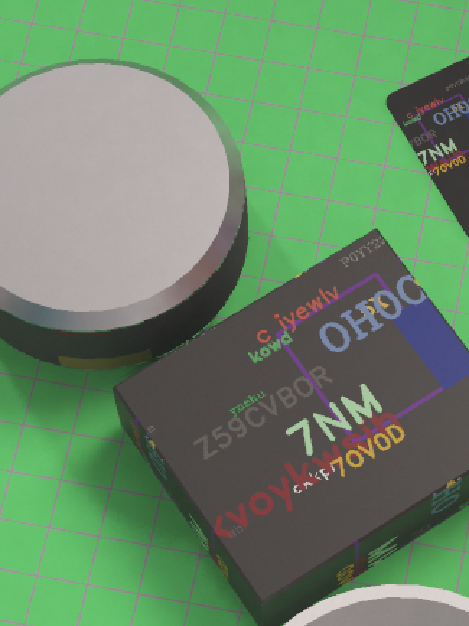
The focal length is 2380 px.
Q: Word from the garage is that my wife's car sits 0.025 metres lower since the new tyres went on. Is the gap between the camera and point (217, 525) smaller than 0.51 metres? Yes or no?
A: no
